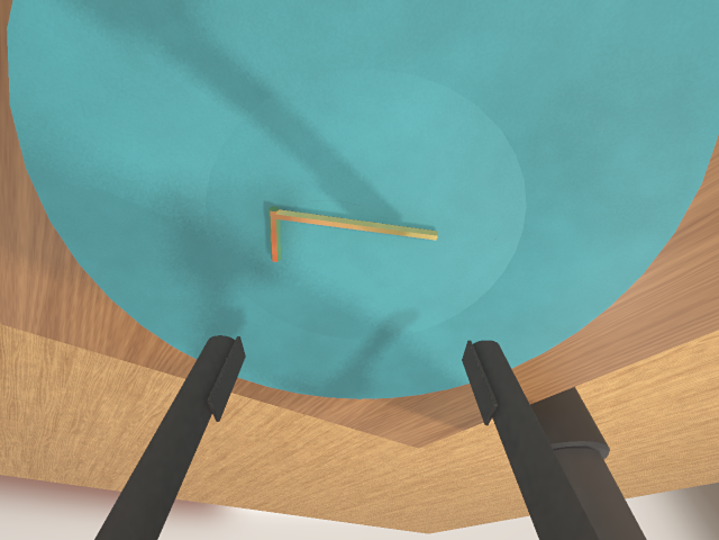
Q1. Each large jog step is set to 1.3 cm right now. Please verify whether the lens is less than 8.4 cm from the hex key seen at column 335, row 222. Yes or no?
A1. no

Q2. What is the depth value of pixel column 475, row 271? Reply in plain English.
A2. In camera coordinates, pixel column 475, row 271 has a depth of 15.4 cm.

